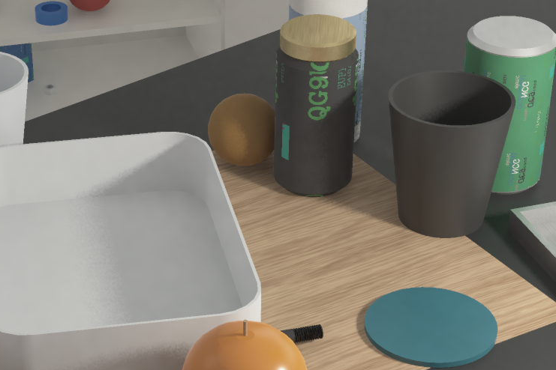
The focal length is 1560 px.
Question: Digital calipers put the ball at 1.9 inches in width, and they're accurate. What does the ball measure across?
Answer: 1.9 inches wide.

